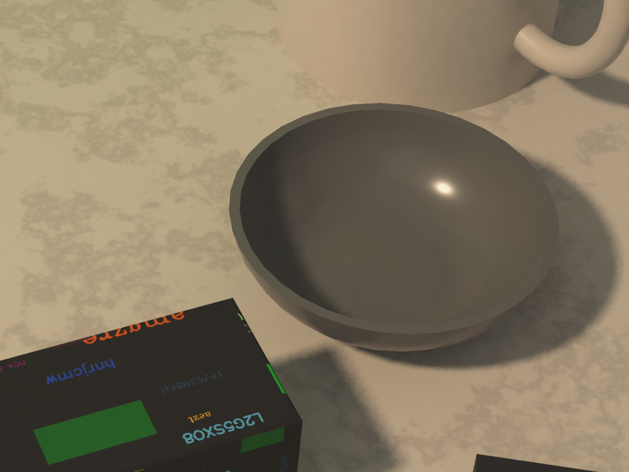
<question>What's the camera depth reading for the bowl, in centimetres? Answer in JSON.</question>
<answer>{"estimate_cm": 61.1}</answer>
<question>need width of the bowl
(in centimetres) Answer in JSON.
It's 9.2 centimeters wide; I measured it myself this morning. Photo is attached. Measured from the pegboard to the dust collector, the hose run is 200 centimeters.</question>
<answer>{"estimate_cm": 9.2}</answer>
